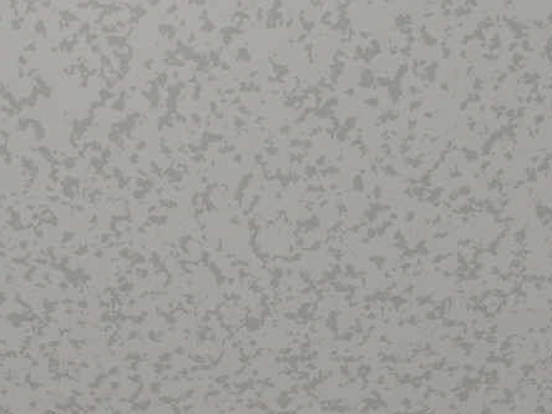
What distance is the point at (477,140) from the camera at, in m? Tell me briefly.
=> The range from the camera to the point at (477,140) is 0.16 meters.
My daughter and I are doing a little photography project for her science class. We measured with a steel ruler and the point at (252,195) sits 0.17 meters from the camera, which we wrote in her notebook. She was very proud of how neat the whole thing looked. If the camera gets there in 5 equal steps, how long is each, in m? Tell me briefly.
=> That would be 0.034 meters.
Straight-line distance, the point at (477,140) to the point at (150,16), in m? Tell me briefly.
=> Measured point to point, the point at (477,140) and the point at (150,16) are 0.081 meters apart.
